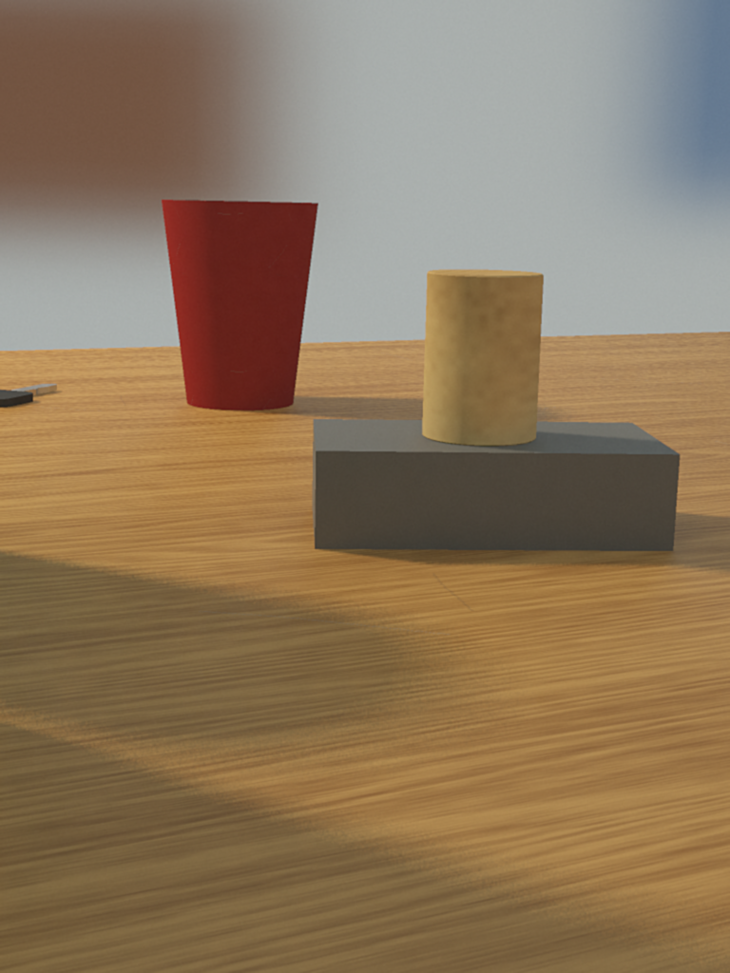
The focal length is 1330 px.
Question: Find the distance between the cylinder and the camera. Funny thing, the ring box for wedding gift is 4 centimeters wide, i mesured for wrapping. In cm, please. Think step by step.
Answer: Physical size ≈ 2.9 cm
Opposite edges: (425, 356), (539, 359)
Size in pixels = sqrt((539 - 425)^2 + (359 - 356)^2) = 114 px
Depth = focal length * physical size / size in pixels = 1330 * 2.9 / 114 = 33.8 cm
